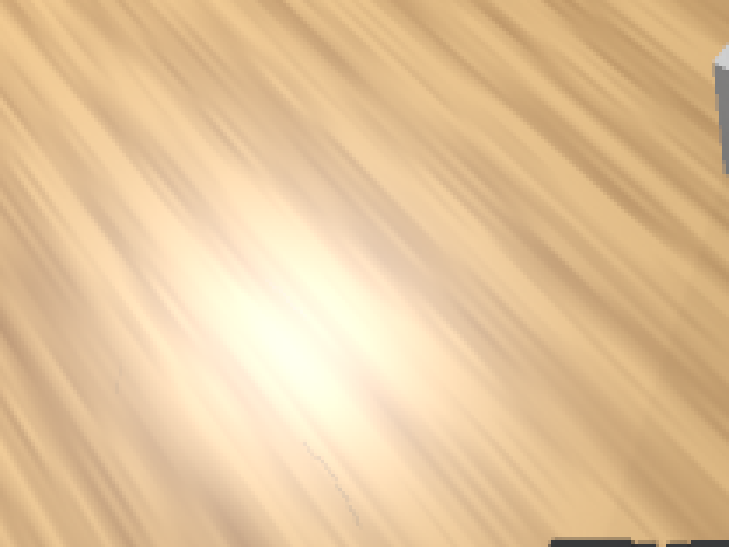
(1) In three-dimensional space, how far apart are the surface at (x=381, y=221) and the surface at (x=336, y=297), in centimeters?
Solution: Roughly 1.9 cm.
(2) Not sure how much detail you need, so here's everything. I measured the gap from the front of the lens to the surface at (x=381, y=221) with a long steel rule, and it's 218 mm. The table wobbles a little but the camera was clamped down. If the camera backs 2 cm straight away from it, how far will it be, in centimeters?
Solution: 23.8 cm.
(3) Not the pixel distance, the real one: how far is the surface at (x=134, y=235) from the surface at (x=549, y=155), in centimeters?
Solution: Roughly 9.5 cm.
